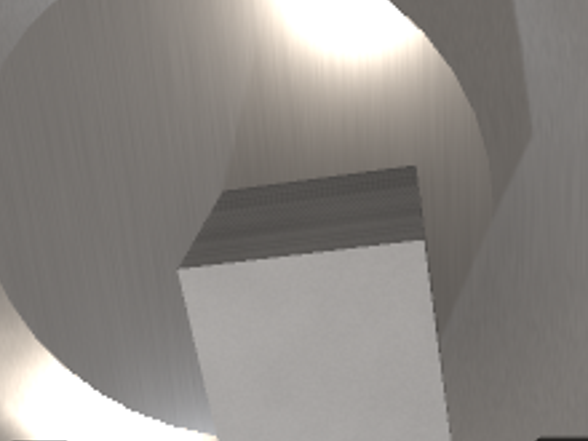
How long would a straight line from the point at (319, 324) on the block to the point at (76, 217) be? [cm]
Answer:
They're about 8 cm apart.
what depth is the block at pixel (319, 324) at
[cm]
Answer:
Its depth is about 16.2 cm.
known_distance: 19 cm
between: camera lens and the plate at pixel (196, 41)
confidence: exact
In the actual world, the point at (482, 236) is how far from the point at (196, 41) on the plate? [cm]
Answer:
Straight line: 8.1 cm.
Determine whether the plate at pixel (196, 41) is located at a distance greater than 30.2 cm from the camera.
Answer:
no
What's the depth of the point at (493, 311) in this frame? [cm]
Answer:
The depth is 20.4 cm.
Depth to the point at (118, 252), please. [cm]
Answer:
21.1 cm from the camera.
